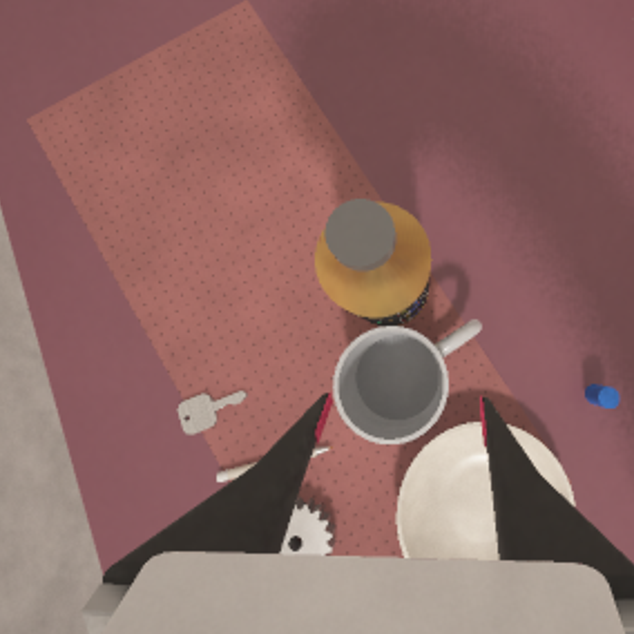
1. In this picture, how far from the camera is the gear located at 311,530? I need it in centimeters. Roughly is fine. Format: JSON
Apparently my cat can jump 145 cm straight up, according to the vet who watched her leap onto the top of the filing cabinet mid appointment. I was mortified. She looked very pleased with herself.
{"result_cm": 37}
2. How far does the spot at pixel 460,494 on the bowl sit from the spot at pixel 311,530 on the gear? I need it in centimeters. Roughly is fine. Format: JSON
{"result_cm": 11}
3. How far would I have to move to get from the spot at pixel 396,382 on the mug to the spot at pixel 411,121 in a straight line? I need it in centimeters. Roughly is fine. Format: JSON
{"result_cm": 22}
